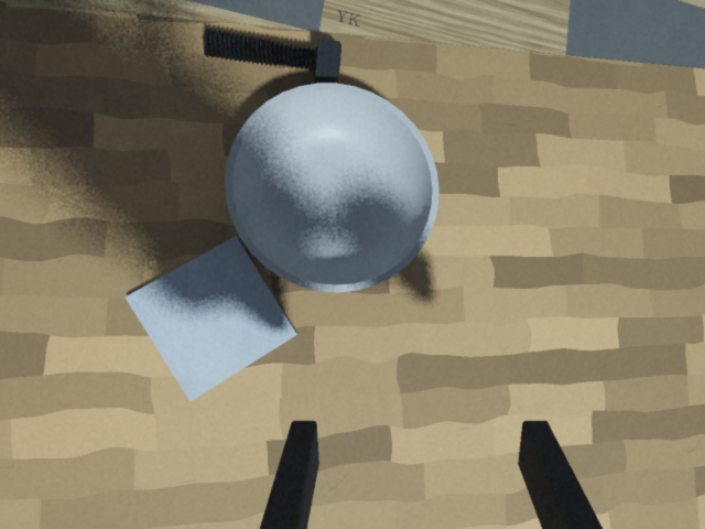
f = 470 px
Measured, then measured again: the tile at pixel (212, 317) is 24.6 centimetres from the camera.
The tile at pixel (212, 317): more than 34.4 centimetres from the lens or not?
no

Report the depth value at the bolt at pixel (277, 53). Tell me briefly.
The depth is 25.2 centimetres.

